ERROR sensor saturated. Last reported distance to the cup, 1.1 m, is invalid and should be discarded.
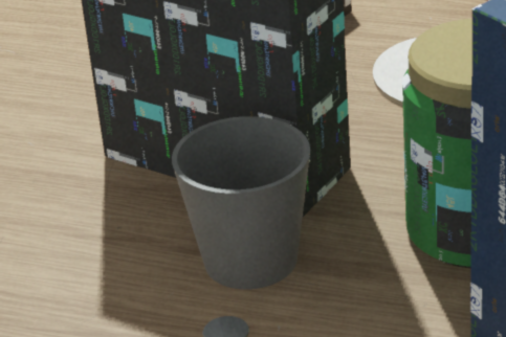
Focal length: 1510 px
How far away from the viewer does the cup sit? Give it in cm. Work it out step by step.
Real span ≈ 9.9 cm
Endpoints: (229, 118), (280, 280)
Span in the image = sqrt((280 - 229)^2 + (280 - 118)^2) = 170 px
Distance = focal length * real span / span in the image = 1510 * 9.9 / 170 = 87.9 cm
